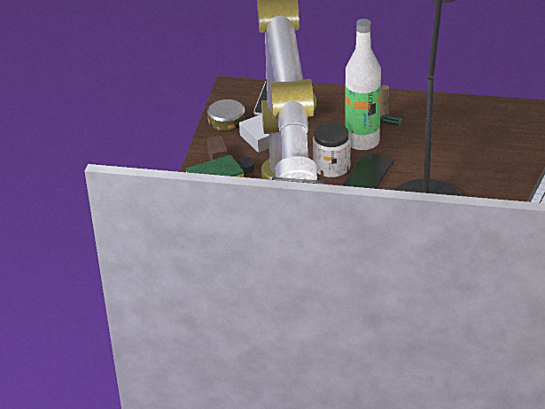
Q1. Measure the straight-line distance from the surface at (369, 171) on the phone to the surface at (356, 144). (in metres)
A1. It comes to 0.1 m.

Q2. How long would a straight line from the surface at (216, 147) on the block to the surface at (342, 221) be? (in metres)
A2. Approximately 0.71 m.

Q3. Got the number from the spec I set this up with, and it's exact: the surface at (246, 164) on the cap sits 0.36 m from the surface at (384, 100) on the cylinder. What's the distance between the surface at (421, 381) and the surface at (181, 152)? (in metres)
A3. I get 2.25 m.

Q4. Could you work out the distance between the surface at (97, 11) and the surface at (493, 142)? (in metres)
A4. I get 2.73 m.

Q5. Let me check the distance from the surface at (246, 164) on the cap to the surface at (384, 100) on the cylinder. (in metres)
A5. 0.36 m, going by the figure you gave.

